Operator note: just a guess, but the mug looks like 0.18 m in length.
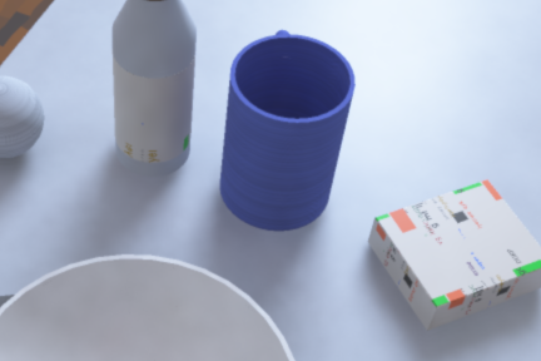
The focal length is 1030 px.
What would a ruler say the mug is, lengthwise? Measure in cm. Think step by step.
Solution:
Distance from the camera ~ 66.8 cm
Endpoints: (258, 226), (302, 35)
Size in the image = sqrt((302 - 258)**2 + (226 - 35)**2) = 196 px
Actual size = distance from the camera * size in the image / focal length = 66.8 * 196 / 1030 = 12.7 cm
